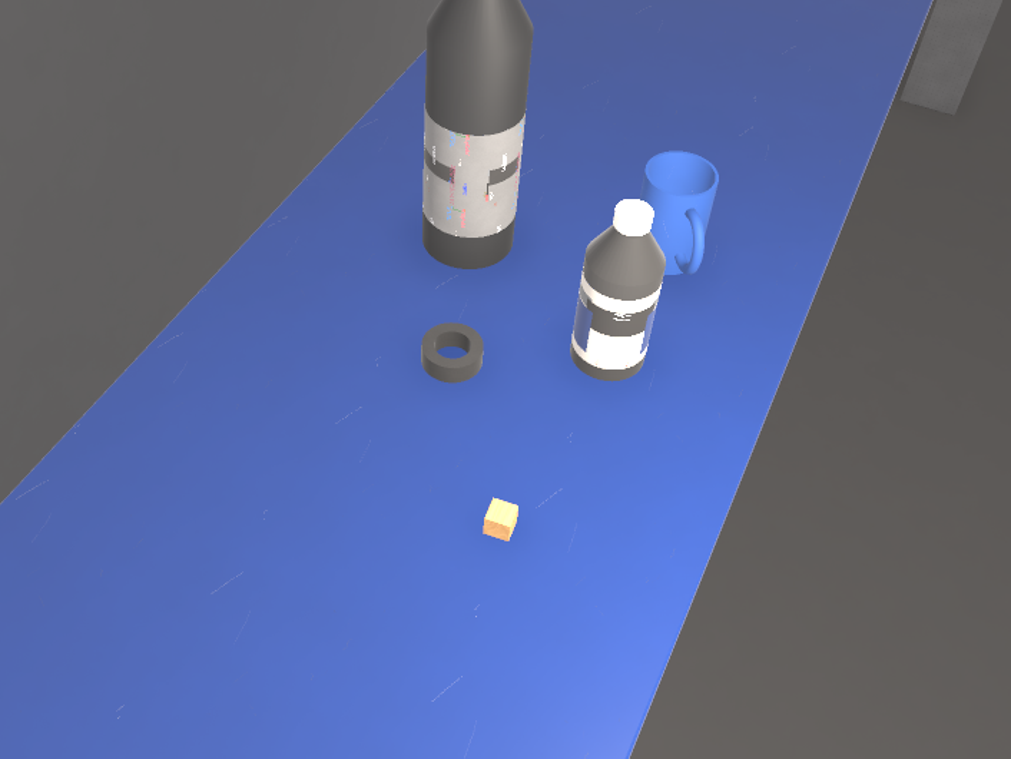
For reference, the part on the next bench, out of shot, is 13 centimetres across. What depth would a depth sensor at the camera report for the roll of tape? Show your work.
Physical size ≈ 5.1 cm
Edge pixels: (421, 352), (481, 352)
Size in the image = 481 - 421 = 60 px
Focal length ≈ 1170 px
Depth = focal length * physical size / size in the image = 1170 * 5.1 / 60 = 99.5 cm
